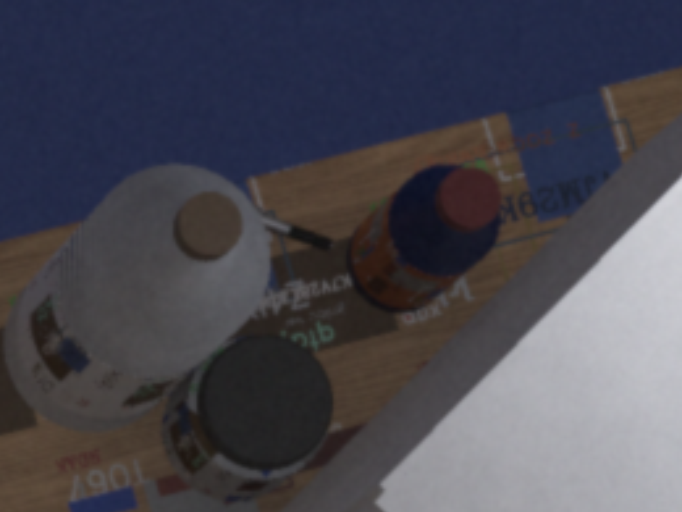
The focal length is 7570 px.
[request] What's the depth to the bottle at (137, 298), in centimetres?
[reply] About 353 centimeters from the camera.
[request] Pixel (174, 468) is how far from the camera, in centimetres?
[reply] Approximately 377 centimeters.
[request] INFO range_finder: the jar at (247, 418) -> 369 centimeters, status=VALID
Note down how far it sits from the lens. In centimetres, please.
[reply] The depth is 369 centimeters.
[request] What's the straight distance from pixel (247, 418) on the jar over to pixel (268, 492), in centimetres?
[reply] It comes to 9 centimeters.
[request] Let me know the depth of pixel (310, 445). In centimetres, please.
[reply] 369 centimeters.
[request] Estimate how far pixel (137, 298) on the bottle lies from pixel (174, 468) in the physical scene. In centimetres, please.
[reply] It comes to 26 centimeters.
